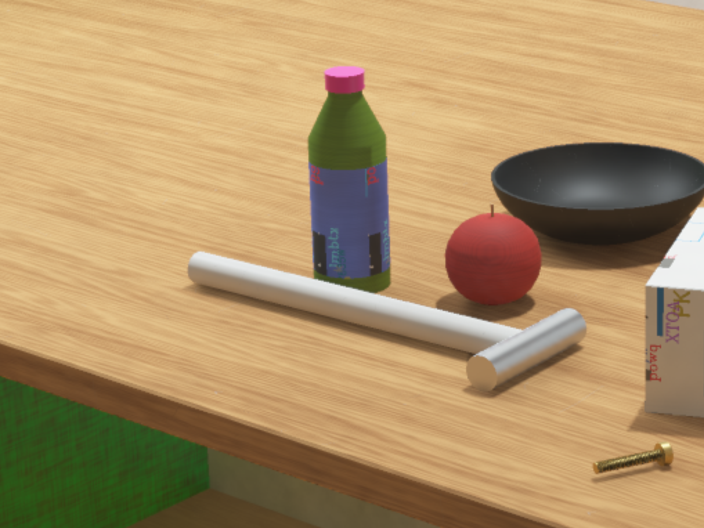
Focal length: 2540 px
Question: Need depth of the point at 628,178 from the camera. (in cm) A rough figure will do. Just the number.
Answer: 212

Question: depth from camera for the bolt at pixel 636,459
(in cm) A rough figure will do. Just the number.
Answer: 161

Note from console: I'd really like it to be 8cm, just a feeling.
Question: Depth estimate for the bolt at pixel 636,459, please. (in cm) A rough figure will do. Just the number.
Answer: 161

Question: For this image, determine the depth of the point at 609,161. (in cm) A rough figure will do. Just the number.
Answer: 213

